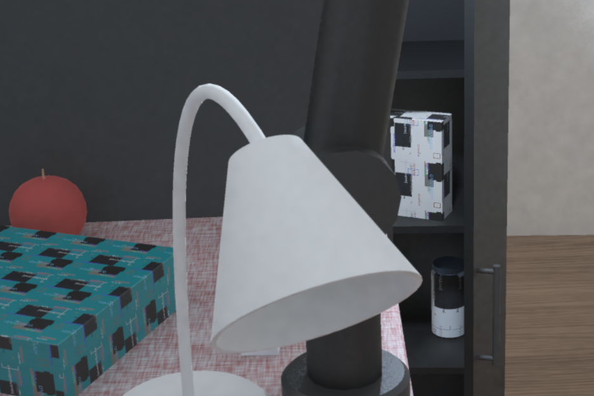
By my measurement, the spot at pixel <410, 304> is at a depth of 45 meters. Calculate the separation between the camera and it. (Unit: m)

That 45 meters doesn't fit this picture. I'd estimate 2.427 meters.

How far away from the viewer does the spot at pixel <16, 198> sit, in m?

The camera is 1.197 meters from the spot at pixel <16, 198>.

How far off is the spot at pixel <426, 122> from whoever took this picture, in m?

About 2.085 meters from the camera.

